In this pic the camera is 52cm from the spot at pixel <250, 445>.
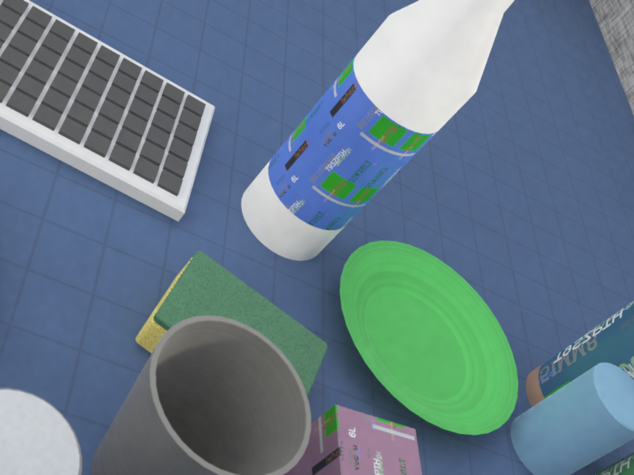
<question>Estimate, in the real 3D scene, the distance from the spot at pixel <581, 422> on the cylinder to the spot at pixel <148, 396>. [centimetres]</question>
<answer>39.7 centimetres</answer>
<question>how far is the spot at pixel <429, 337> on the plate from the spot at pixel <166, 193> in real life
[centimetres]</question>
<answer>26.1 centimetres</answer>
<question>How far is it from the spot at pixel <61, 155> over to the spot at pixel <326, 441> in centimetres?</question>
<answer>28.5 centimetres</answer>
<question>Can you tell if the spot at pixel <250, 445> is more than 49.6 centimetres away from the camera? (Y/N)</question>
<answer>Y</answer>
